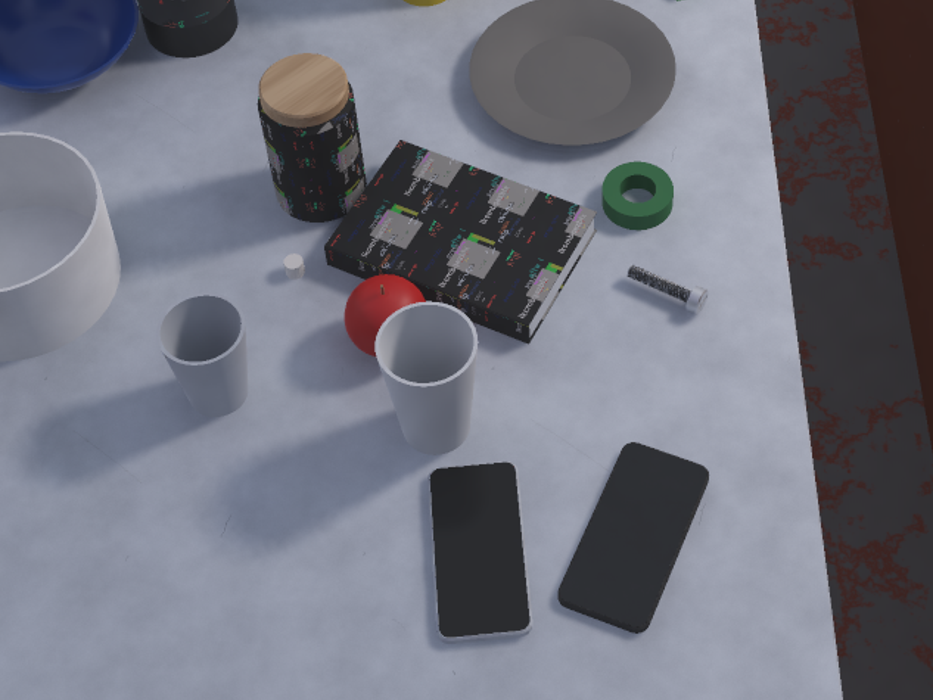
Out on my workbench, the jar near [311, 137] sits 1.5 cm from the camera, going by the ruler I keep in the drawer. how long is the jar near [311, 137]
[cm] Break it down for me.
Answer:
1.5 cm can't be right, so I'll go by the picture.
Depth ≈ 152.9 cm
Opposite edges: (298, 55), (325, 221)
Apparent size = sqrt((325 - 298)^2 + (221 - 55)^2) = 168 px
Focal length ≈ 1800 px
Real size = depth * apparent size / focal length = 152.9 * 168 / 1800 = 14.3 cm
